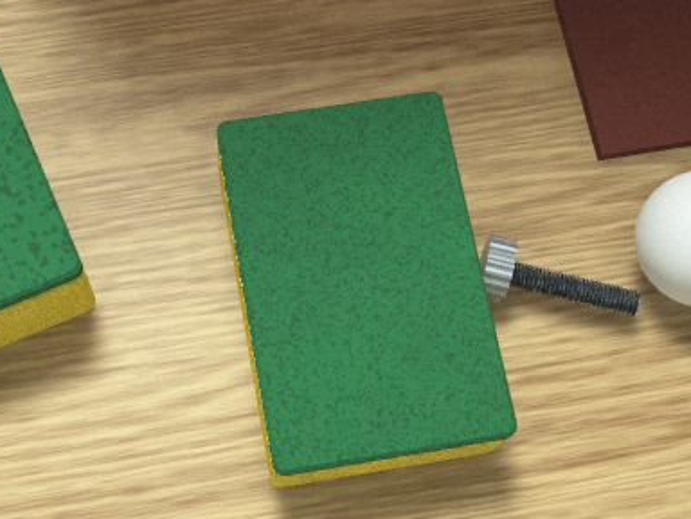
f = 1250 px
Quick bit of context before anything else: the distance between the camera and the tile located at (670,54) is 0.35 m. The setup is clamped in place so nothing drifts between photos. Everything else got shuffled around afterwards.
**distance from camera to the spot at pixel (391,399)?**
0.29 m

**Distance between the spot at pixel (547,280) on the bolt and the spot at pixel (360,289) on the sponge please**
0.05 m

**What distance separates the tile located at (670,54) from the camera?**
0.35 m

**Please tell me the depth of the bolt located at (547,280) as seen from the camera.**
0.32 m

